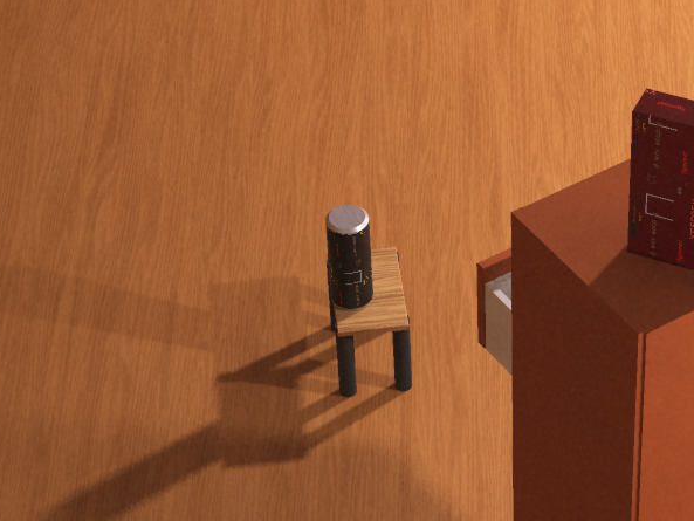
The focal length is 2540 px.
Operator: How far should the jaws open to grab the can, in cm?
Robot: 5 centimeters
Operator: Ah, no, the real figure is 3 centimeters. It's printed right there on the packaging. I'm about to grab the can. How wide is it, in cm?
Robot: 3 centimeters
